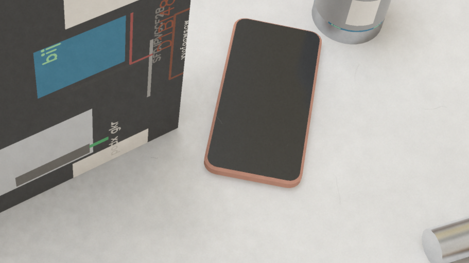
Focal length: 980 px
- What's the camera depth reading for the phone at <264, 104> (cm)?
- roughly 71.7 centimeters
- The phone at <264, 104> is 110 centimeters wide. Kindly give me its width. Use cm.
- 110 centimeters can't be right. It looks like about 6.9 centimeters.
